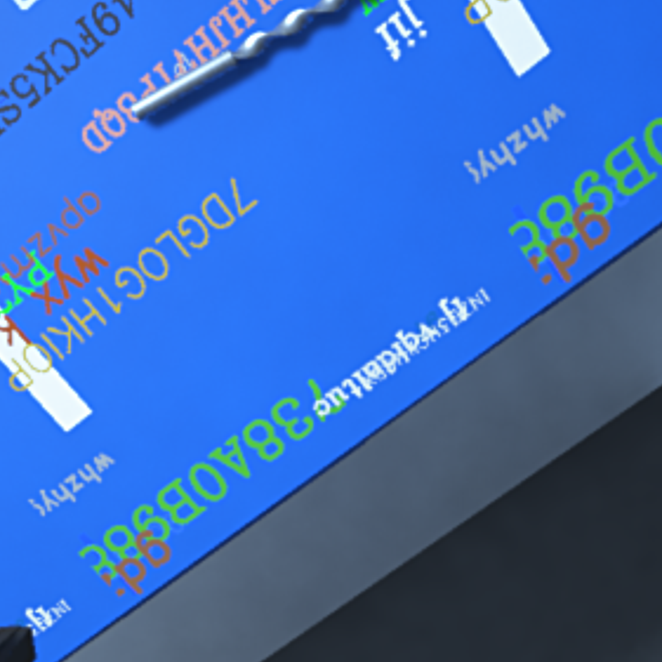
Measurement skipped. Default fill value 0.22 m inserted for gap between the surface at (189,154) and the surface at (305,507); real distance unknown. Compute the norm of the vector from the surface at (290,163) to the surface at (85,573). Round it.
0.14 m.

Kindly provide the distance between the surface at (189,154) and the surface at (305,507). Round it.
0.84 m.

